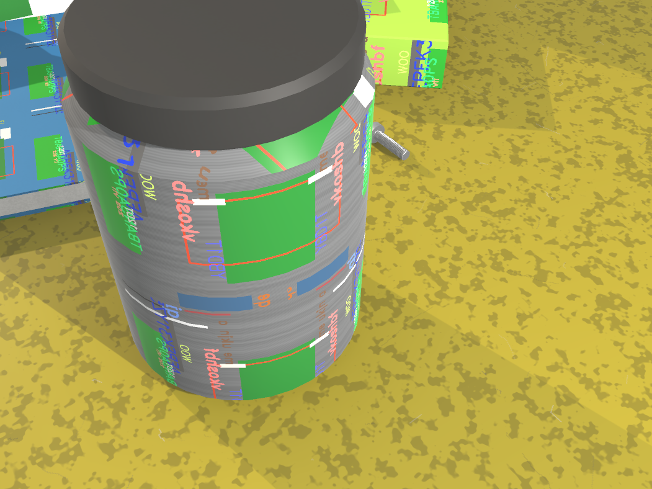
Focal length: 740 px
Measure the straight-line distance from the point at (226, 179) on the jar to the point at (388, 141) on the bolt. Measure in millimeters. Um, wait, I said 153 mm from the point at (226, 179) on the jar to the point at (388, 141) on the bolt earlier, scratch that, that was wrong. 173 mm
